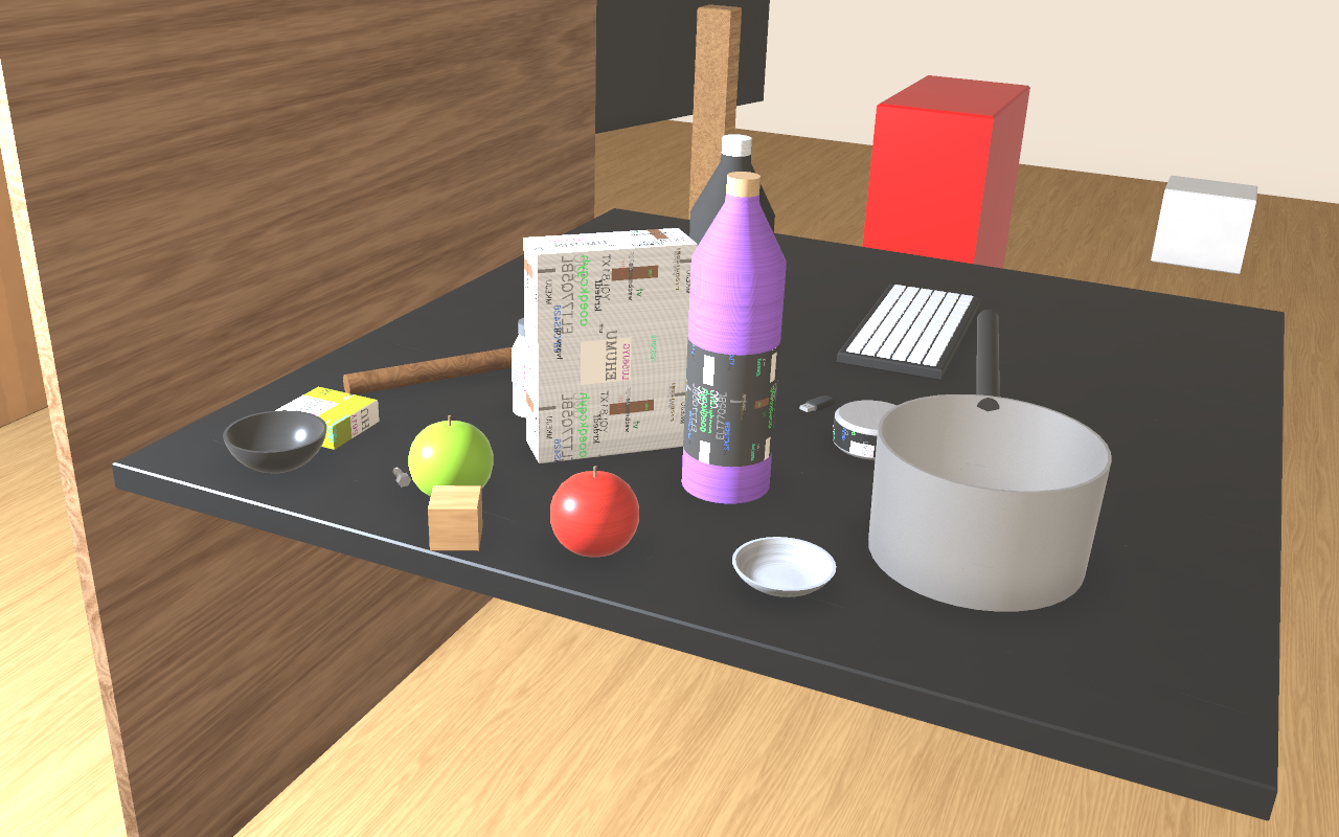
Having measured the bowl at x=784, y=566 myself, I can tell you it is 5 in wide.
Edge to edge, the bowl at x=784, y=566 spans 5 in.
